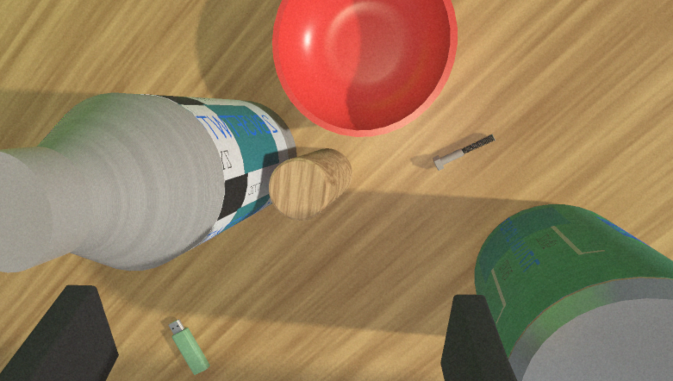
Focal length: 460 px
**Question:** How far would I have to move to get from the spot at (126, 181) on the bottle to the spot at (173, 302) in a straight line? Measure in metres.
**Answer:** 0.168

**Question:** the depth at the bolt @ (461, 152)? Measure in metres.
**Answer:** 0.224

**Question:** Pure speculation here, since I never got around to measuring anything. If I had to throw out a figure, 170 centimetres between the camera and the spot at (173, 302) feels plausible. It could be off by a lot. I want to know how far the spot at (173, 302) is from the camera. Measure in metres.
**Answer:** 0.278

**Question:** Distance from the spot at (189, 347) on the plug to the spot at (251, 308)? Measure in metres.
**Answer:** 0.046

